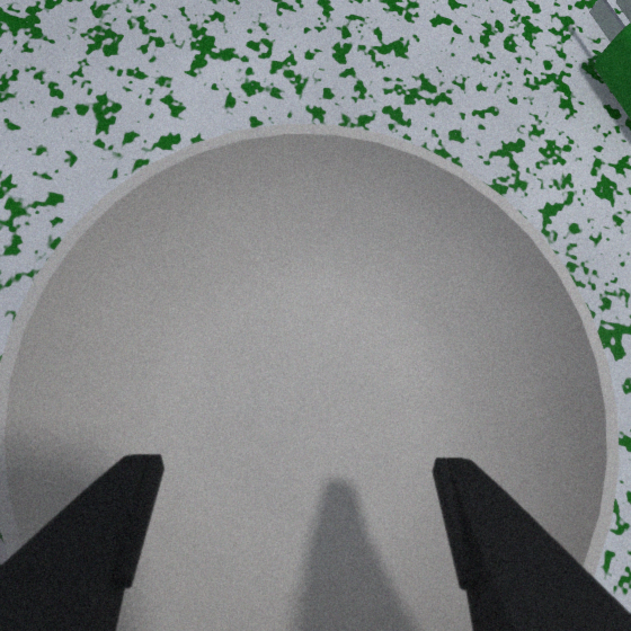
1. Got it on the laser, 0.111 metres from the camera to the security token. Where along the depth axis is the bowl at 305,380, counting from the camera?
0.143 metres
